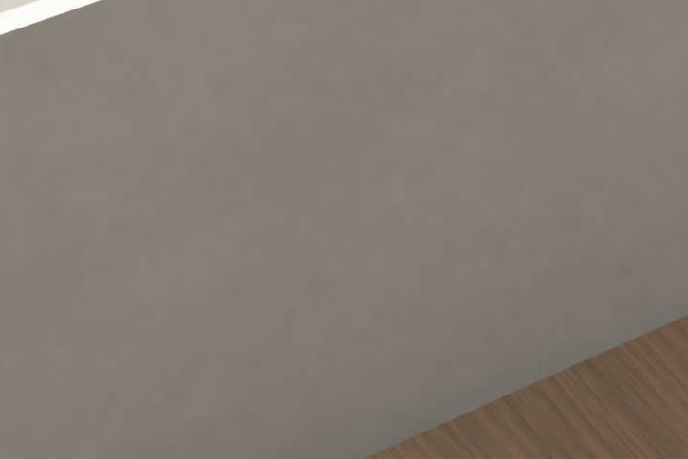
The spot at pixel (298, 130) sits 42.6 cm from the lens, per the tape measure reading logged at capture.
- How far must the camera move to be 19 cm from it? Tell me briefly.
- That comes to 23.6 cm.
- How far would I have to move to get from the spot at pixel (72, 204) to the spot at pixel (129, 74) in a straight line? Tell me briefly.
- Straight line: 4.5 cm.
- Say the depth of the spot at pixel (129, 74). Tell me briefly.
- Depth: 37.9 cm.
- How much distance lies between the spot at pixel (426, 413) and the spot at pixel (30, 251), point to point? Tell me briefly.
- I get 22 cm.
